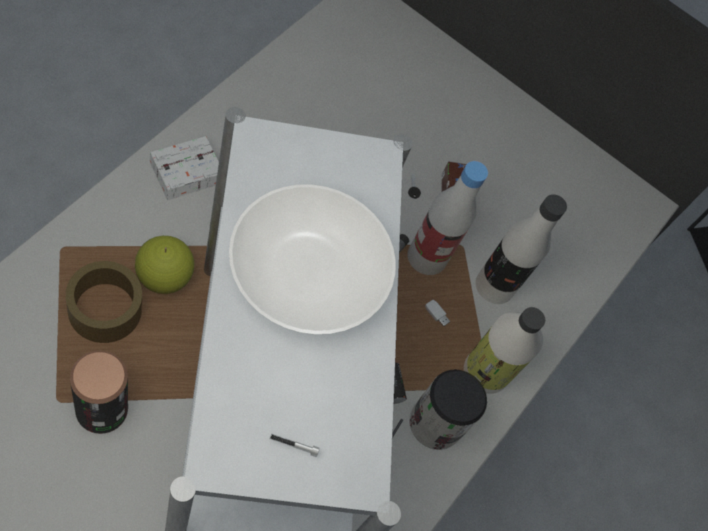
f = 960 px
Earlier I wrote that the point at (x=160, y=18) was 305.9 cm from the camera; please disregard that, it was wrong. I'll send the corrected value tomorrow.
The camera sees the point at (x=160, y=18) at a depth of 237.5 cm.
